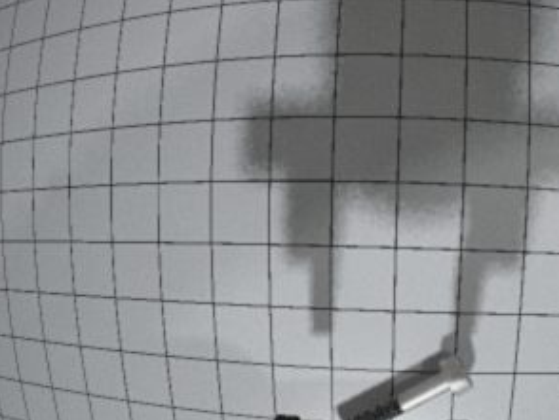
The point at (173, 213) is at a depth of 19.7 cm.
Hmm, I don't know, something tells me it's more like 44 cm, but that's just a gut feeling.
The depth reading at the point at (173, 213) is 19.7 cm.
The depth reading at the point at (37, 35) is 21.6 cm.
